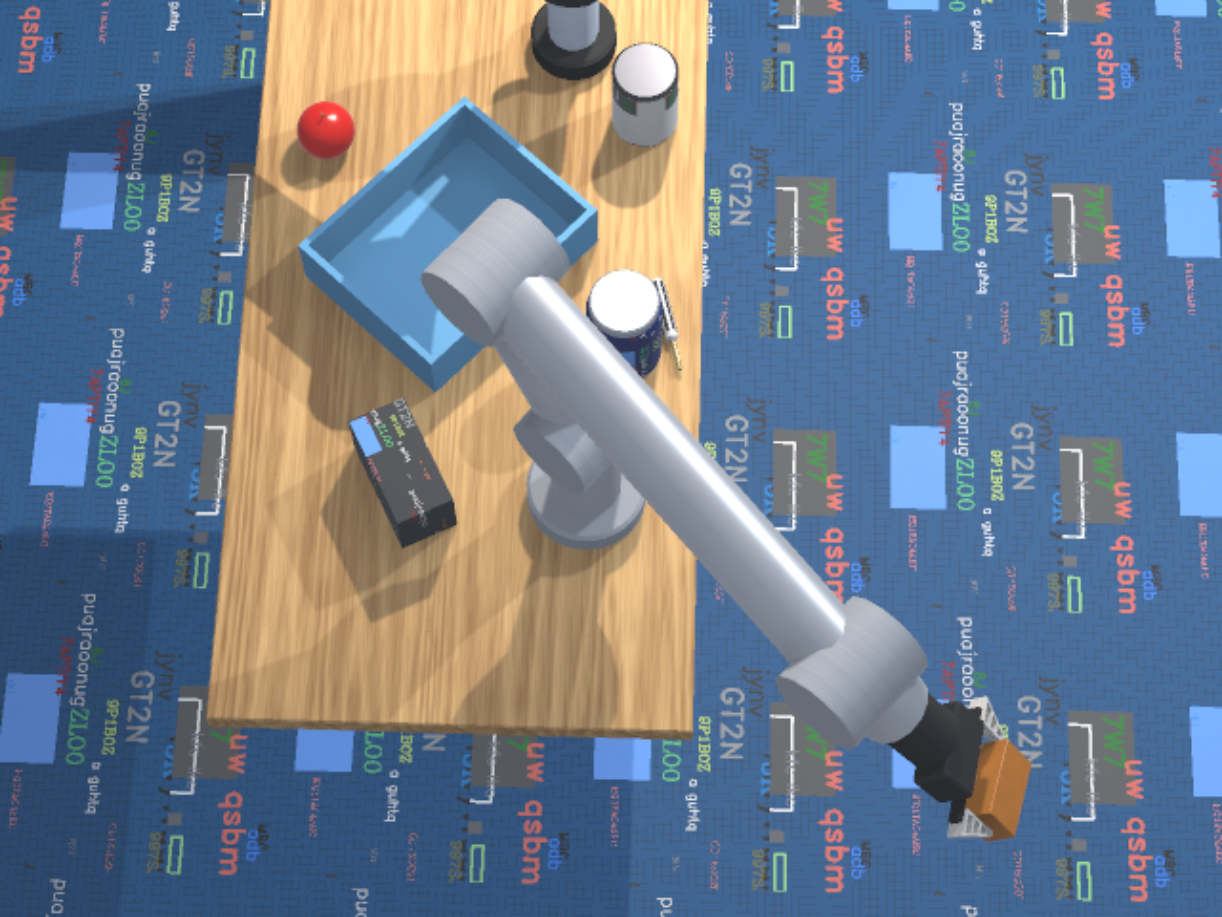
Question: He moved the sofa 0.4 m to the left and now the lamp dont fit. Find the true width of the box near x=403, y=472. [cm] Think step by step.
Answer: Depth ~ 294.2 cm
Endpoints: (373, 486), (431, 459)
Size in pixels = sqrt((431 - 373)**2 + (486 - 459)**2) = 64 px
Focal length ~ 2820 px
True size = depth * size in pixels / focal length = 294.2 * 64 / 2820 = 6.7 cm
